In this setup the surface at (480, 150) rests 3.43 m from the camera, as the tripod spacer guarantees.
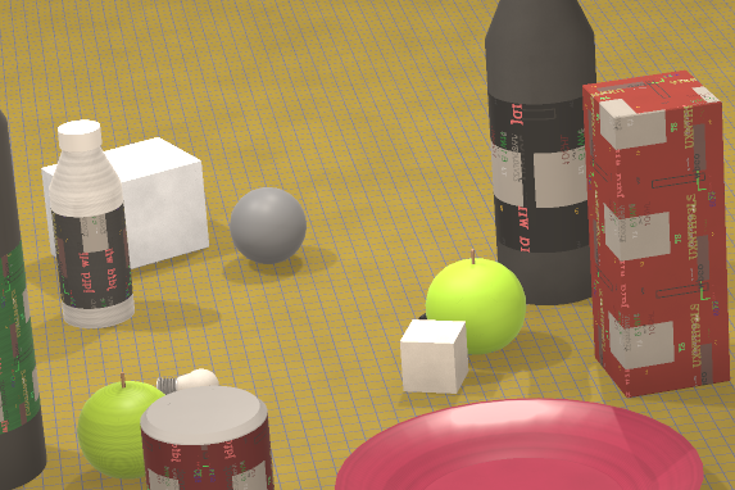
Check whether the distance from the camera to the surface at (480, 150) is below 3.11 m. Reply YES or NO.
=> NO
